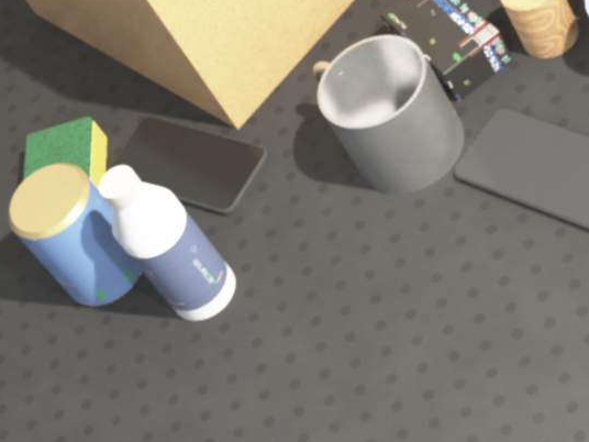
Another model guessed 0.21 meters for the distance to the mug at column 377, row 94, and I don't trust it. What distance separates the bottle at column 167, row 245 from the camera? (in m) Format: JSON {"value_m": 1.6}
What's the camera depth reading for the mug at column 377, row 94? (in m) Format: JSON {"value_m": 1.7}
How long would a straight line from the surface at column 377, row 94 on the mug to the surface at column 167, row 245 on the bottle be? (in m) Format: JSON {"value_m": 0.23}
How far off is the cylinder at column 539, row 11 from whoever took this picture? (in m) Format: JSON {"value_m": 1.64}
